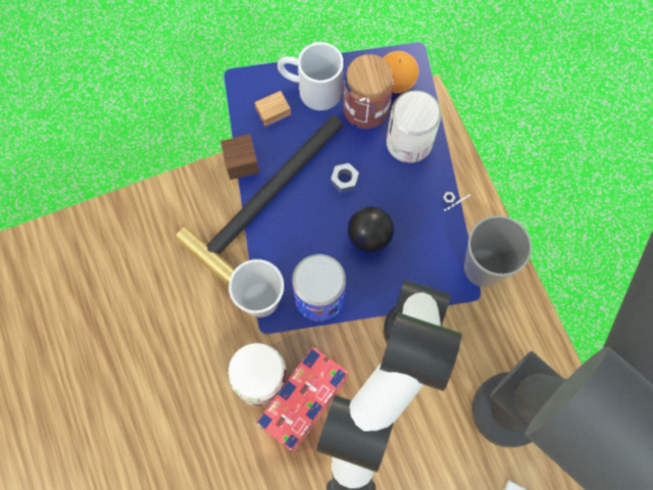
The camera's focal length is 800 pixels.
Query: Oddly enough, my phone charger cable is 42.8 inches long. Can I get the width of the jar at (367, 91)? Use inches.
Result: around 2.9 inches
